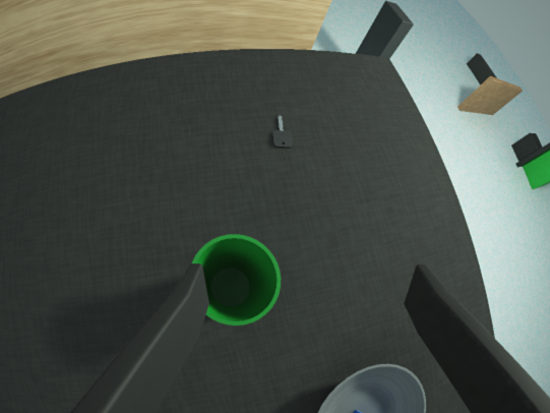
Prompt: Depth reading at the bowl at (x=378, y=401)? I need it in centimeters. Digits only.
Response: 27.1

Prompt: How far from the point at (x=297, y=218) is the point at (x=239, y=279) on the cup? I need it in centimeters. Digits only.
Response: 10.1

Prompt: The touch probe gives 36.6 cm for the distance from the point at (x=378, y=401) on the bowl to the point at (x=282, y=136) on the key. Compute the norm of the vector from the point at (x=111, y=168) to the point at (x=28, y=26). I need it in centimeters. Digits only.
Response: 62.7

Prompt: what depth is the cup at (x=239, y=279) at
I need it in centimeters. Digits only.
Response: 29.5

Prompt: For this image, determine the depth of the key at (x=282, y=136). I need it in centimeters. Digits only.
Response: 36.8

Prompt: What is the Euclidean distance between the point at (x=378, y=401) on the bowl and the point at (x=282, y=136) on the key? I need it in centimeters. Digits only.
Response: 36.6

